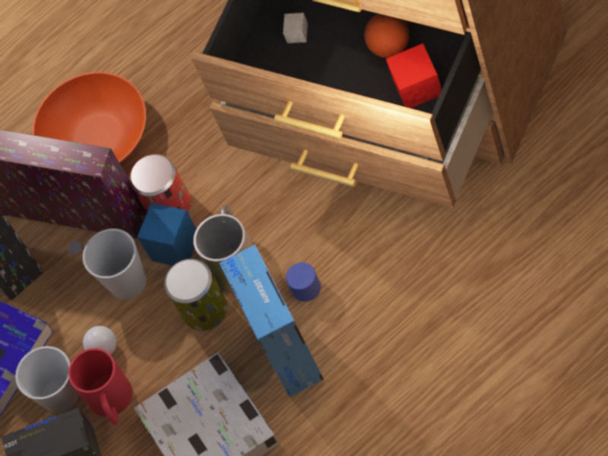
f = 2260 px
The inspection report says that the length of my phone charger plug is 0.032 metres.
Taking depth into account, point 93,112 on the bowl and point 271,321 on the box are 0.65 metres apart.
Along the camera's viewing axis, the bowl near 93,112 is 3.73 metres out.
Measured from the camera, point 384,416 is 3.37 metres away.
